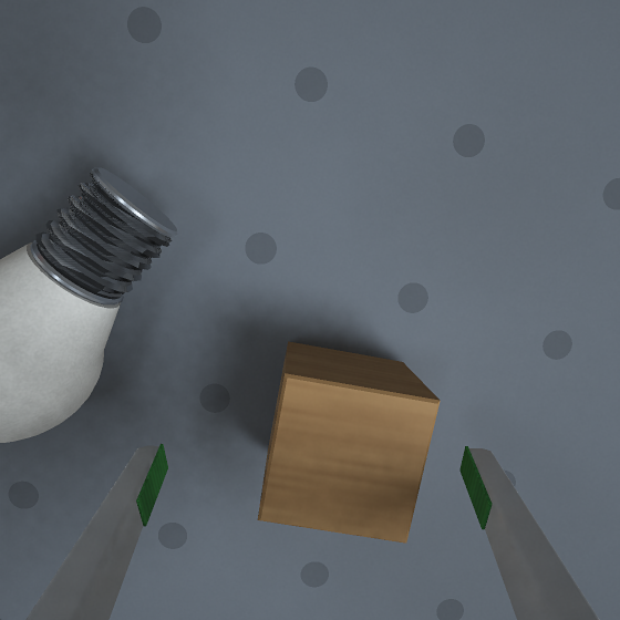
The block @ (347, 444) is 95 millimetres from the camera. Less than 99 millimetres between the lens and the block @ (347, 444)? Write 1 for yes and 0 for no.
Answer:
1
